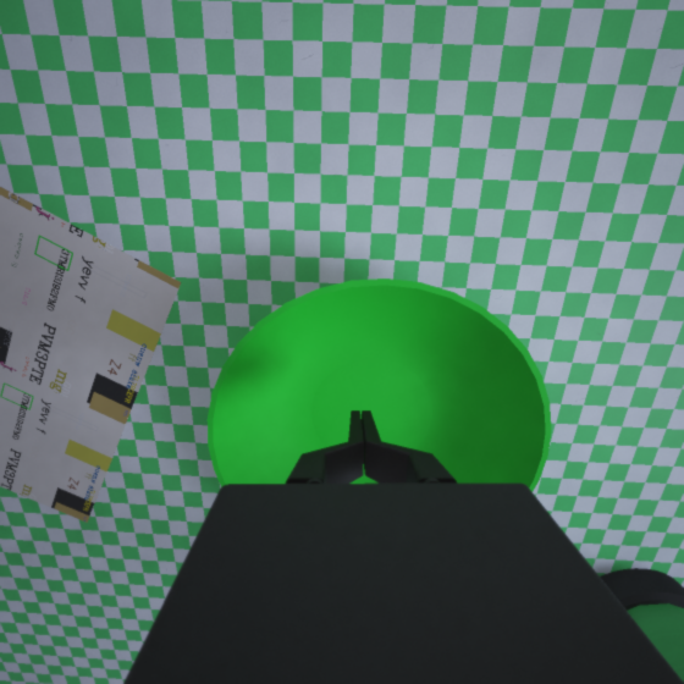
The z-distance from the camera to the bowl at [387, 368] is 0.19 m.
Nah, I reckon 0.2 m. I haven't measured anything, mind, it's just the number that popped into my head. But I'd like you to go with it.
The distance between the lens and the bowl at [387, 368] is 0.19 m.
